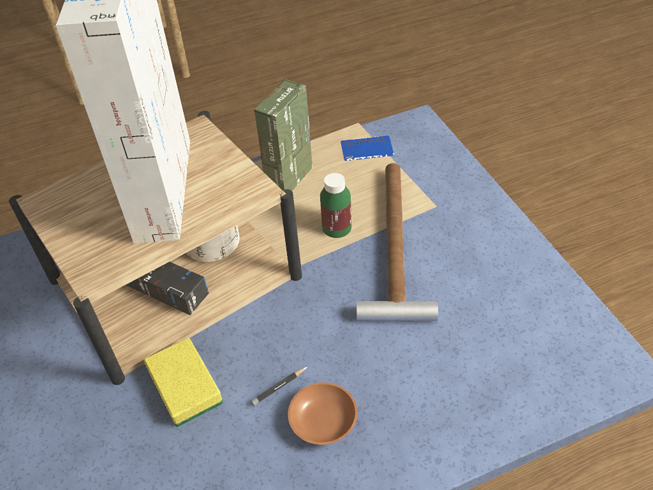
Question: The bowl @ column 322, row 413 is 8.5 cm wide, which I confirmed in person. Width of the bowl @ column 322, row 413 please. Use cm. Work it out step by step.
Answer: Physical size ≈ 8.5 cm (from the question)
No estimate is needed, so the answer is 8.5 cm.
